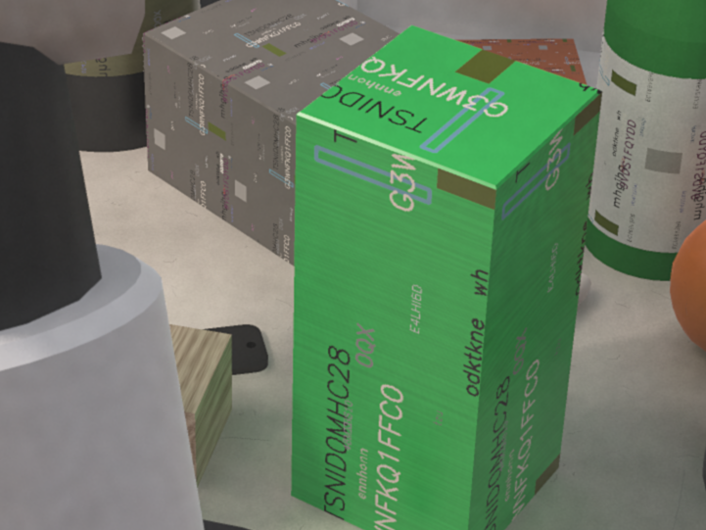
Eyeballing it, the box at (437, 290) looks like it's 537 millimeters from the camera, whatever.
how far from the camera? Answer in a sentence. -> The camera is 679 millimeters from the box at (437, 290).
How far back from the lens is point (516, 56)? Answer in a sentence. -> I'd say 2450 millimeters.
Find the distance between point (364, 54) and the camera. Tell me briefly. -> 891 millimeters, roughly.
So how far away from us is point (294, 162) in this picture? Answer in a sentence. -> It's 857 millimeters away.
